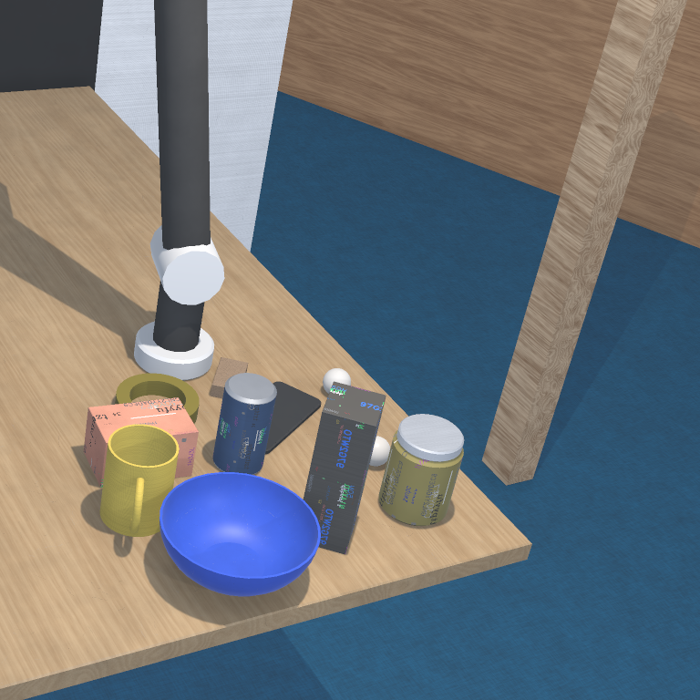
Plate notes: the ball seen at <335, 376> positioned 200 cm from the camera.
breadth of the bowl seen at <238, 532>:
18 cm
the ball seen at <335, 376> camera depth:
200 cm
